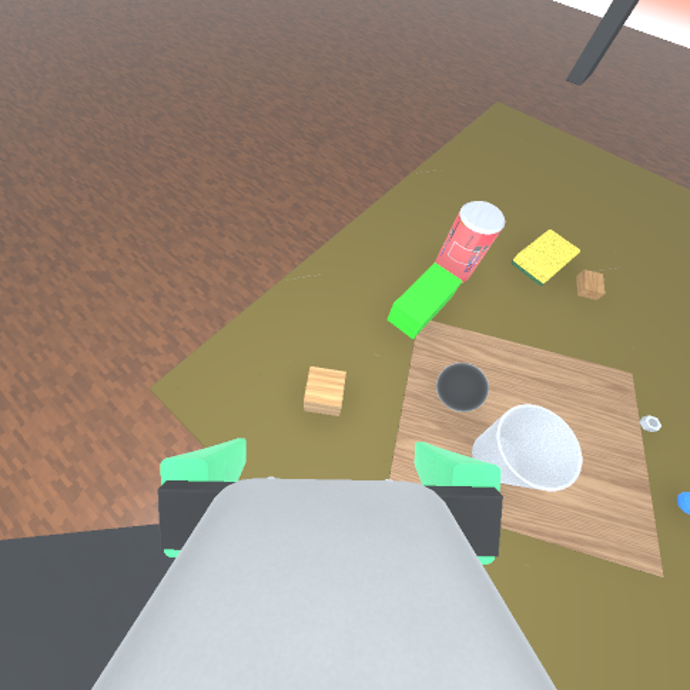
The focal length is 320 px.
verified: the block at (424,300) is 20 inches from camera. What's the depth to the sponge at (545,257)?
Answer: 23.7 inches.
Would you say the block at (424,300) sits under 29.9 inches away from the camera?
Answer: Yes.
